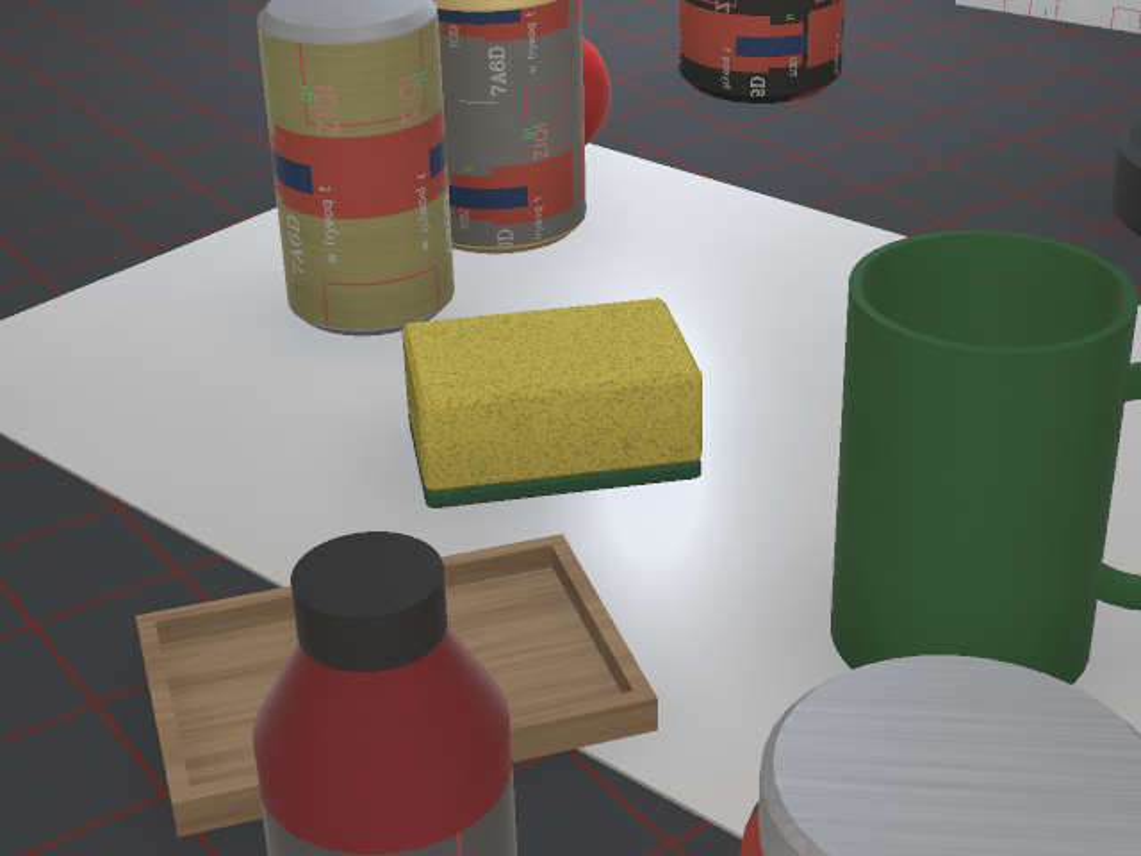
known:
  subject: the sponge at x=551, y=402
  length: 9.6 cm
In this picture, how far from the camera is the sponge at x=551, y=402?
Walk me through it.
Actual size ≈ 9.6 cm (given)
Opposite edges: (408, 417), (701, 387)
Apparent size = √((701 − 408)² + (417 − 387)²) = 295 px
Focal length ≈ 1880 px
Depth = focal length × actual size ÷ apparent size = 1880 × 9.6 ÷ 295 = 61.2 cm
